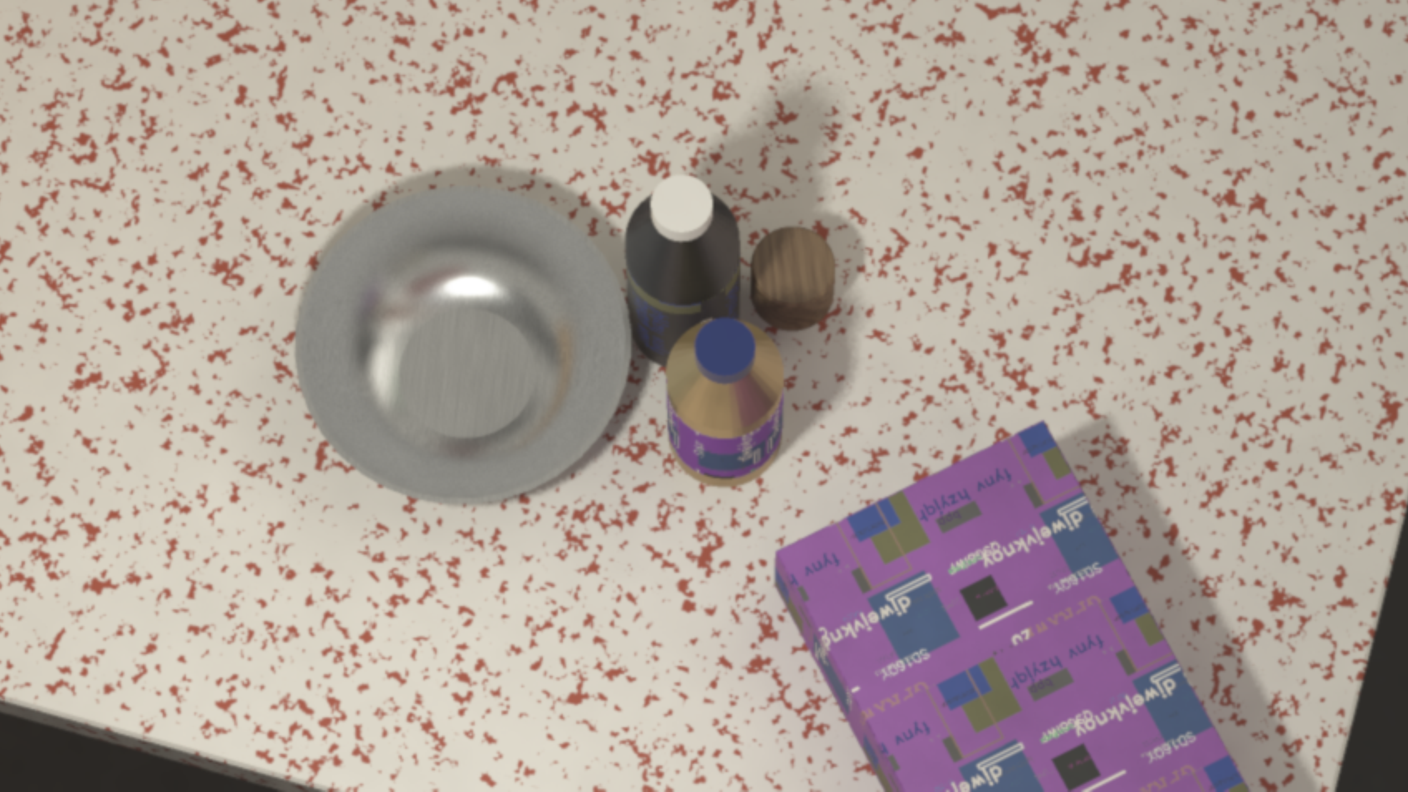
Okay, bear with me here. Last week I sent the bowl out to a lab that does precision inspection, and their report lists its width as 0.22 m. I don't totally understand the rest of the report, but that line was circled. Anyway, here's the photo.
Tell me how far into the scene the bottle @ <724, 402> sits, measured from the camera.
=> That's 3.65 m.
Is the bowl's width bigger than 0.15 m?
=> yes
